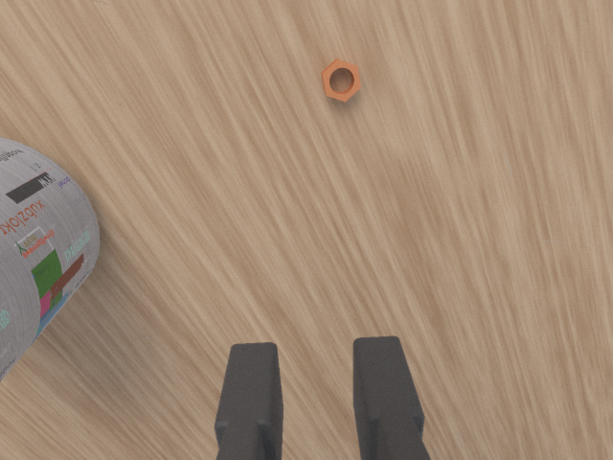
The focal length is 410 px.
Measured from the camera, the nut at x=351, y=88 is 5.8 in away.
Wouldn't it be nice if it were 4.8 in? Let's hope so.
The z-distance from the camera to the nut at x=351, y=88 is 5.8 in.
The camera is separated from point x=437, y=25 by 5.8 in.
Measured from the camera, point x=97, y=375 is 8.2 in away.
